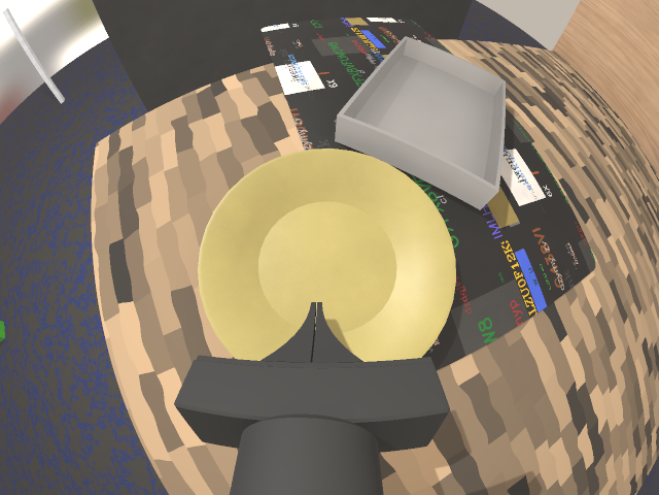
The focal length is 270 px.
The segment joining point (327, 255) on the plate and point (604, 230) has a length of 33.8 cm.
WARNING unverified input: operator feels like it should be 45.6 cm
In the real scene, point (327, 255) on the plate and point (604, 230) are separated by 33.8 cm, point to point.
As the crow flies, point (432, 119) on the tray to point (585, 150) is 28.1 cm.
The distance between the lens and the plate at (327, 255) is 18 cm.
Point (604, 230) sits 20.9 cm from the camera.
